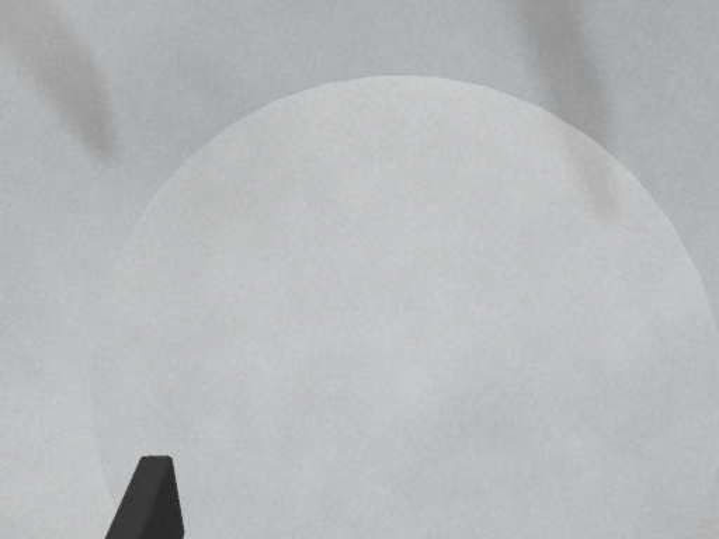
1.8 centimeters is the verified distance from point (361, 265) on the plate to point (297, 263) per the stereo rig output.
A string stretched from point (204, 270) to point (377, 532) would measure 8.6 centimeters.
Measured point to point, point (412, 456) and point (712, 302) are 8.7 centimeters apart.
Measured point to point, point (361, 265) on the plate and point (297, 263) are 1.8 centimeters apart.
